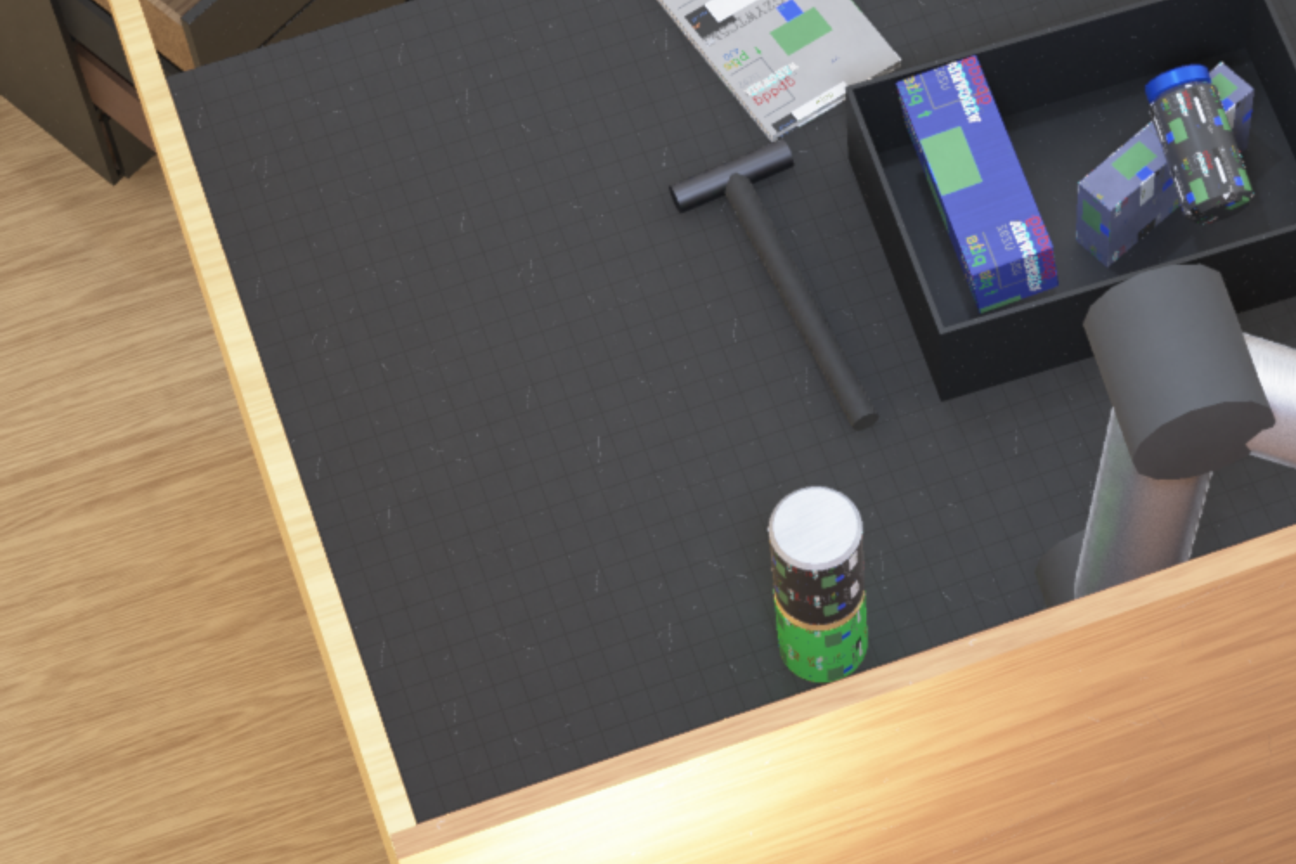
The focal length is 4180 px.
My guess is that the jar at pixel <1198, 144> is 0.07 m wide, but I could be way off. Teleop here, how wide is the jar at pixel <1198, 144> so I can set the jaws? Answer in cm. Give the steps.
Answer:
Depth ≈ 356.2 cm
Opposite edges: (1165, 155), (1231, 133)
Apparent size = √((1231 − 1165)² + (155 − 133)²) = 70 px
Physical size = depth × apparent size ÷ focal length = 356.2 × 70 ÷ 4180 = 6.0 cm
